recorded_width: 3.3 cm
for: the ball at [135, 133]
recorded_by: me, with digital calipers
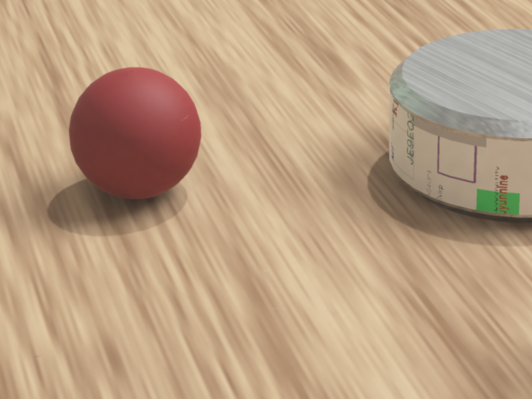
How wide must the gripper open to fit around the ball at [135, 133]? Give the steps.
Physical size ~ 3.3 cm (as stated)
There's nothing to calculate: the width is 3.3 cm.
